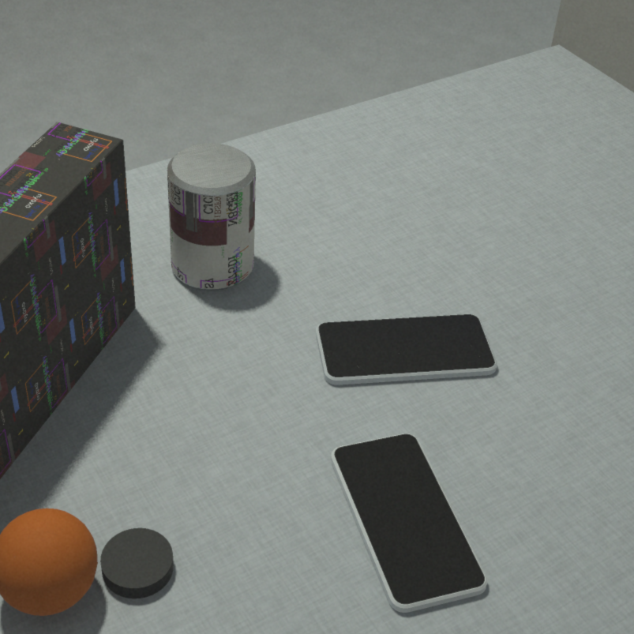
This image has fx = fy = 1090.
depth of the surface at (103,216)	82.4 centimetres
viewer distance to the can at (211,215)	89.7 centimetres
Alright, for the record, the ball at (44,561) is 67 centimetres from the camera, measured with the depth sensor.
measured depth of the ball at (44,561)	67 centimetres
